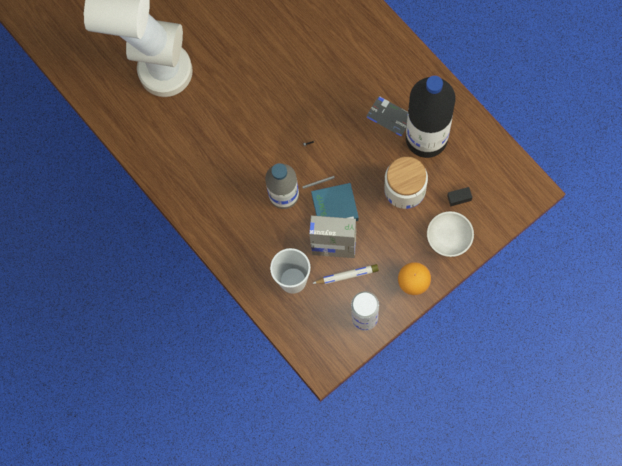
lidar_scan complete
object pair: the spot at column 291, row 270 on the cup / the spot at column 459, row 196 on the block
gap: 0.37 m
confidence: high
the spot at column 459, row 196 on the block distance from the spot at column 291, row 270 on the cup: 0.37 m
